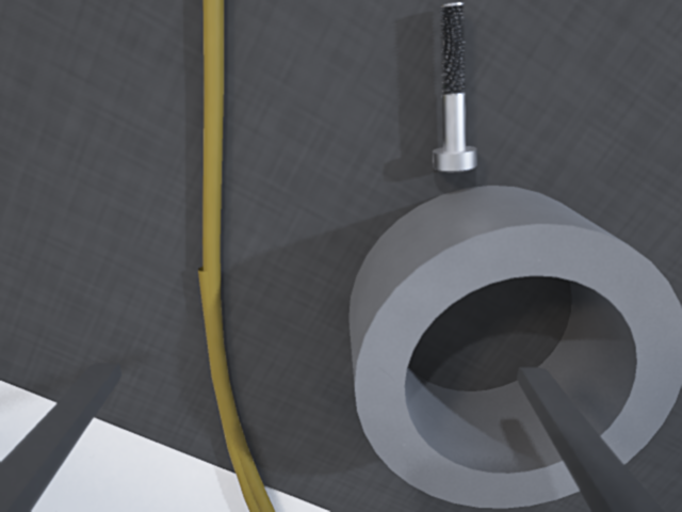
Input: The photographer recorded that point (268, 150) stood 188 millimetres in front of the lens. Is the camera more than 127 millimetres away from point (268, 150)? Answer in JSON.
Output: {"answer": true}
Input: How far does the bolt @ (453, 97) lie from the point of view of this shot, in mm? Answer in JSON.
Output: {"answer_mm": 172}
